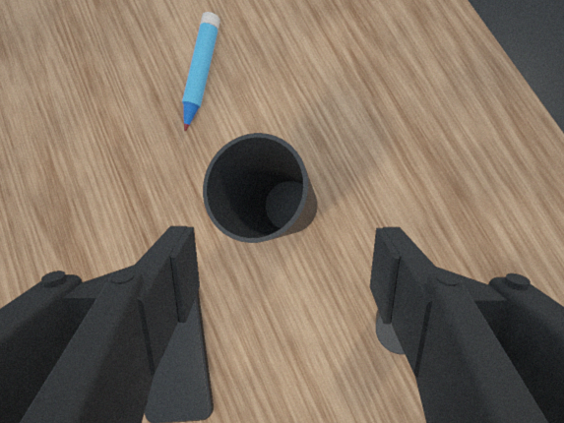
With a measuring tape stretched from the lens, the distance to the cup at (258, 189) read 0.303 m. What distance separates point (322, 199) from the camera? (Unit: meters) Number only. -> 0.314
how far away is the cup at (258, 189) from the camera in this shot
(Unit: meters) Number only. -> 0.303
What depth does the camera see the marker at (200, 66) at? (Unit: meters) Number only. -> 0.344
